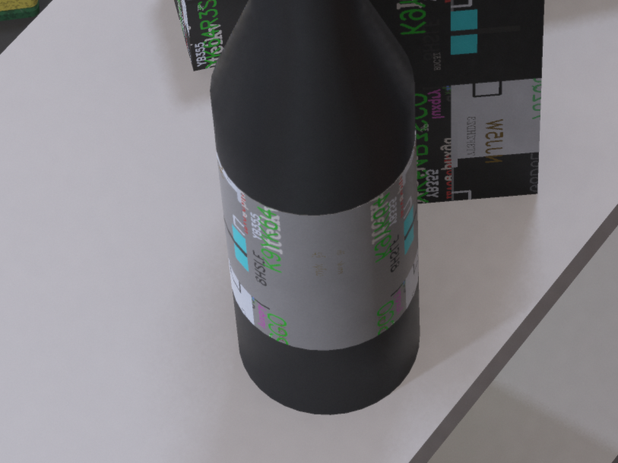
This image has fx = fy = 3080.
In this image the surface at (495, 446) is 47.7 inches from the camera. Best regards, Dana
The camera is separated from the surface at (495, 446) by 47.7 inches.
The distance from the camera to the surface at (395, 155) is 35.5 inches.
